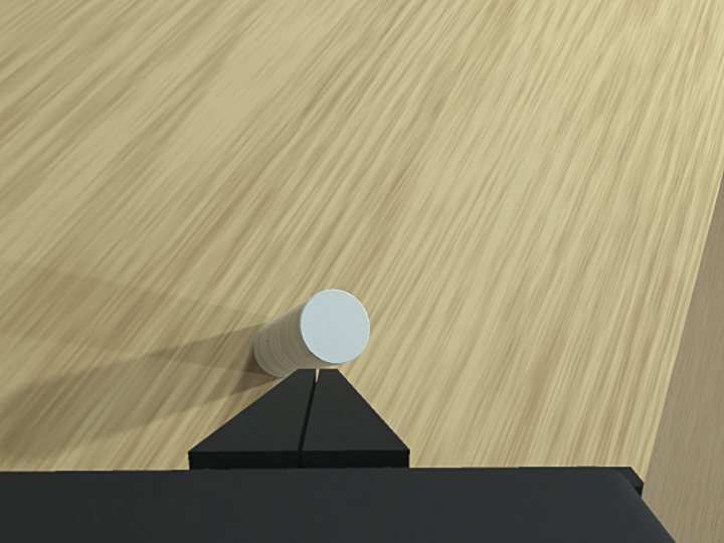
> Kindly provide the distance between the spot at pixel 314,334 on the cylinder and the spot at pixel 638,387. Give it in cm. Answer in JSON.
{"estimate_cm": 30.1}
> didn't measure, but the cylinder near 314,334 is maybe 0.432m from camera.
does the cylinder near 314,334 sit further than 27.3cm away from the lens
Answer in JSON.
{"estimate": false}
